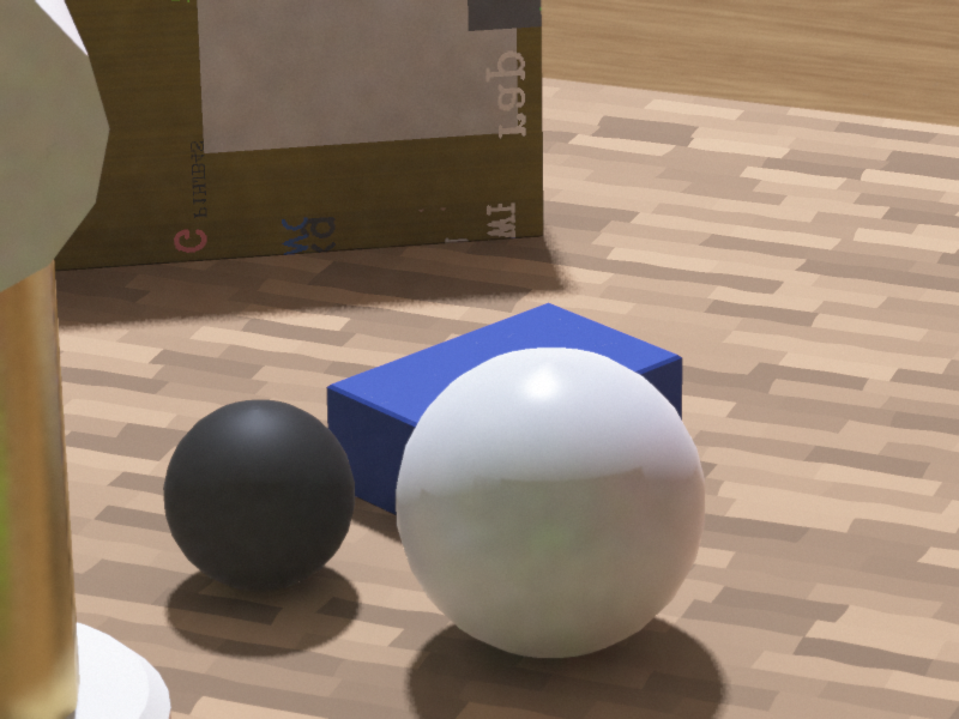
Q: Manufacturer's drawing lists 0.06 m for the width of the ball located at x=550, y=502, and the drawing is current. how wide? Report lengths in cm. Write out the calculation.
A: Actual size ≈ 6.0 cm (your figure)
There's nothing to calculate: the width is 6.0 cm.
